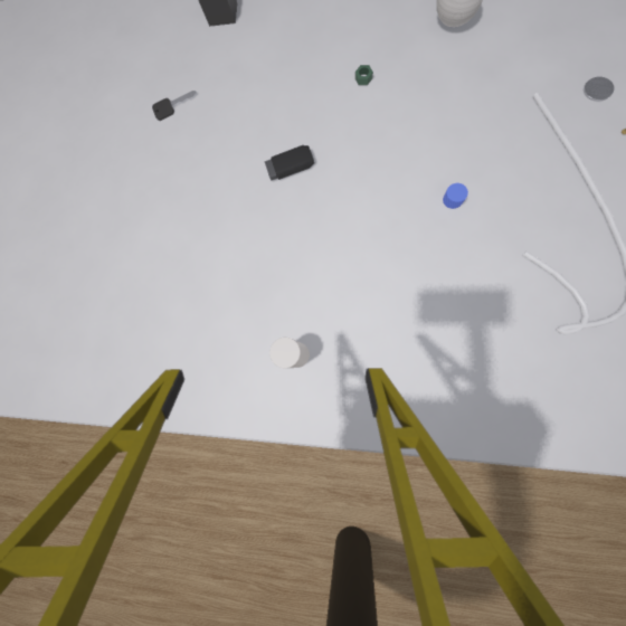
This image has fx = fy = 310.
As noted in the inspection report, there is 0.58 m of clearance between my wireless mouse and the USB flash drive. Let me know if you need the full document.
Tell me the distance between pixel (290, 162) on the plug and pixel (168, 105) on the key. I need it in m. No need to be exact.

0.17

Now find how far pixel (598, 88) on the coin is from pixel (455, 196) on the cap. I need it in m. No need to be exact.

0.17

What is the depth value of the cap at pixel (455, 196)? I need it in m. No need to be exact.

0.28

